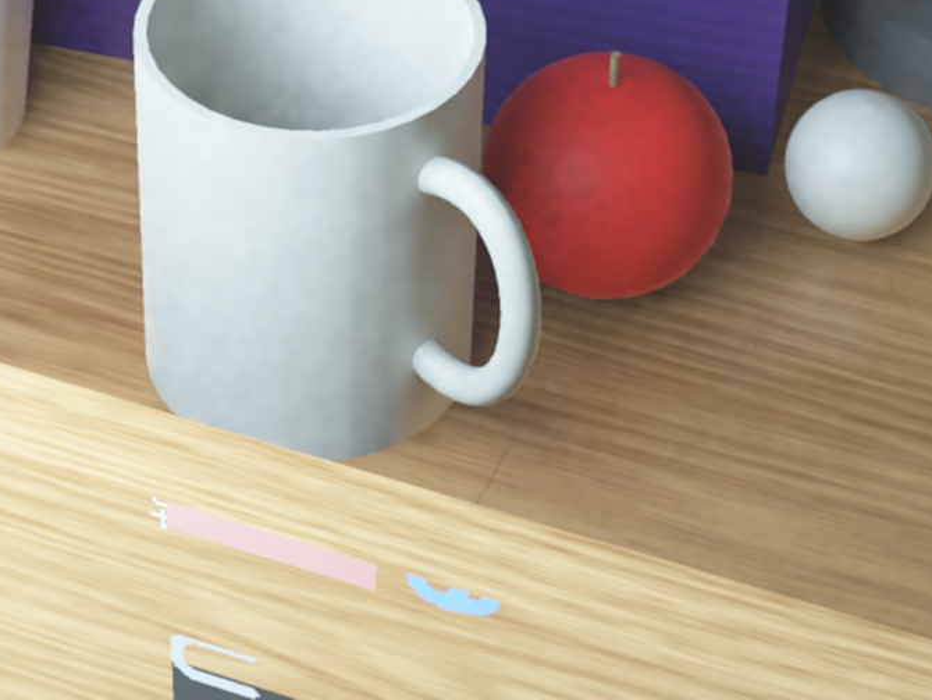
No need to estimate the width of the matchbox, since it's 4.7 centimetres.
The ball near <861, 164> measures 4.2 centimetres across.
